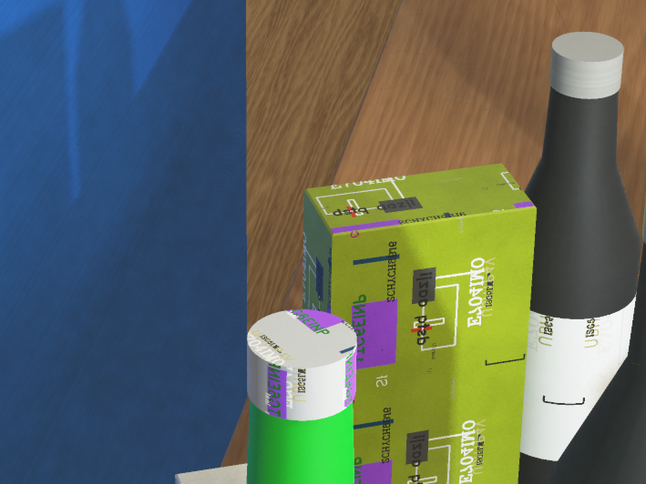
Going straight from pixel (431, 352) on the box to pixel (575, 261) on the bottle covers 3in.
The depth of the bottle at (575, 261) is 38.4in.
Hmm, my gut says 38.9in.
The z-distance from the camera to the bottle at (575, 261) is 38.4in.
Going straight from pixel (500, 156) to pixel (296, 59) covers 89.8in.
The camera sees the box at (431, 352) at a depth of 37.7in.
